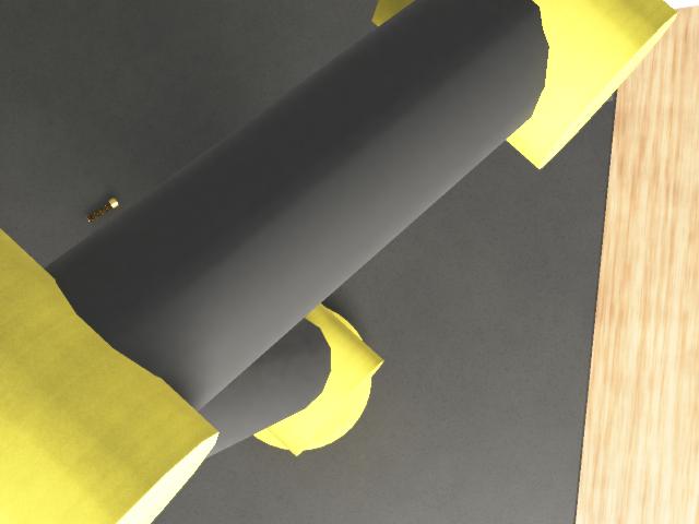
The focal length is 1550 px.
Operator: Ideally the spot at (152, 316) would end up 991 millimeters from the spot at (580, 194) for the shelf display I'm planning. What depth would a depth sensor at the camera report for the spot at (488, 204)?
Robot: 1290 millimeters
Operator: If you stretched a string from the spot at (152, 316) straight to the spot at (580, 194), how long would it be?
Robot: 849 millimeters
